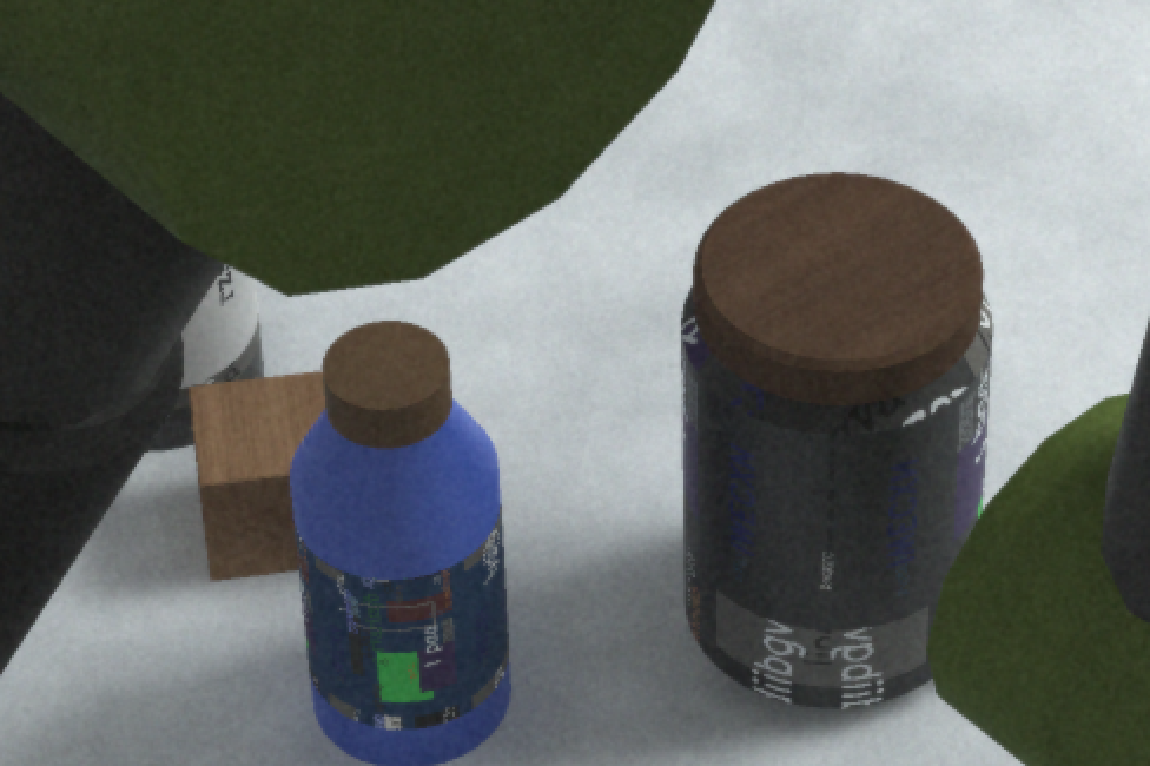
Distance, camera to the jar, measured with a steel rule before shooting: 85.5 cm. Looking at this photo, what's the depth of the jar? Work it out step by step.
Depth = 85.5 cm, as given
No estimate is needed, so the answer is 85.5 cm.
